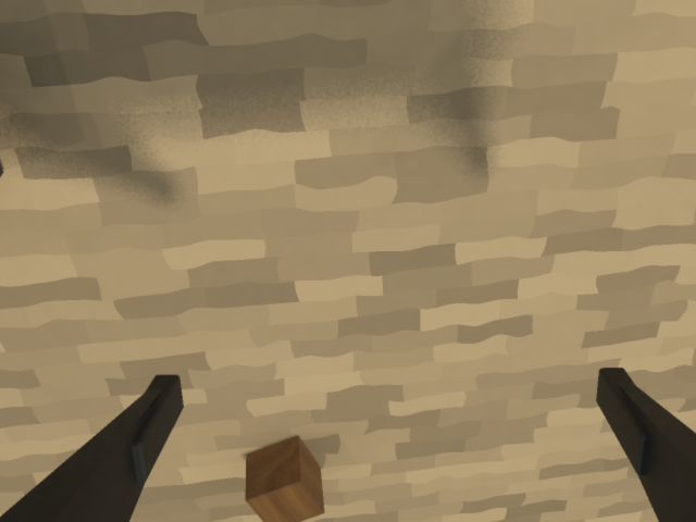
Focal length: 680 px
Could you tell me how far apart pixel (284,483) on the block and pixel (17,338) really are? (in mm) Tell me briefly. Just about 116 mm.
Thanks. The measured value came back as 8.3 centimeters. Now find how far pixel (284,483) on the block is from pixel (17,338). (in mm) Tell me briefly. Straight line: 83 mm.
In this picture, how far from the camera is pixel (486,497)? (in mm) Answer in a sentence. The depth is 243 mm.
